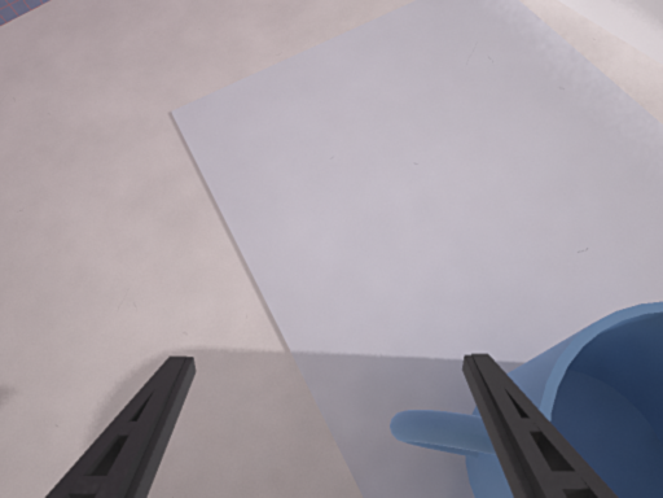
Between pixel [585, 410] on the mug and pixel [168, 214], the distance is 9.7 inches.
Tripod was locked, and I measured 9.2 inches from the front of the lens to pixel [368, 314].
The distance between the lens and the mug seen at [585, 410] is 8 inches.
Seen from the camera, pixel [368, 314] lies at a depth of 9.2 inches.
